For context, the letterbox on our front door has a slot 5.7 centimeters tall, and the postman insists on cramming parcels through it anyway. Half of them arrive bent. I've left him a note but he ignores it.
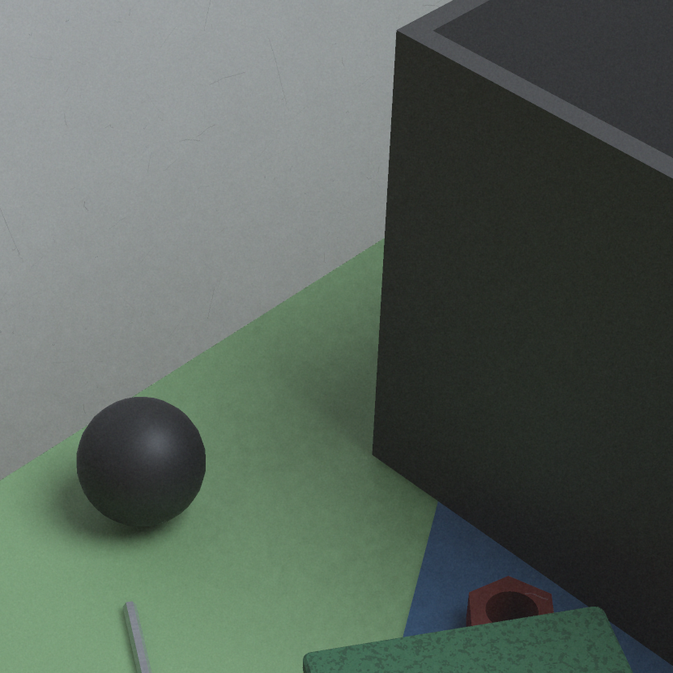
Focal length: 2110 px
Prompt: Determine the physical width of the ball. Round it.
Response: 4 centimeters.

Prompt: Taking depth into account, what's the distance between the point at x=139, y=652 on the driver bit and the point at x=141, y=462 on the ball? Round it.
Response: 6 centimeters.

